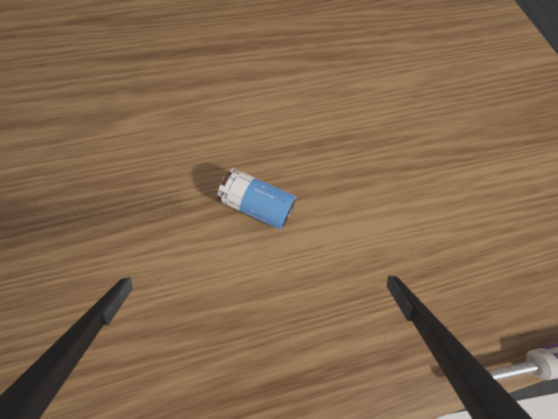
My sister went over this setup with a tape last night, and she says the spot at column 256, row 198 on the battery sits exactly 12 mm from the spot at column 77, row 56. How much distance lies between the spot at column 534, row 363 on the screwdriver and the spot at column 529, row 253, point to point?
~80 mm
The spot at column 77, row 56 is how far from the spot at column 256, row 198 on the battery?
It looks closer to 222 mm, so I'd double-check that 12 mm.
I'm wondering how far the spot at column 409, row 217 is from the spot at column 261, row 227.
~112 mm
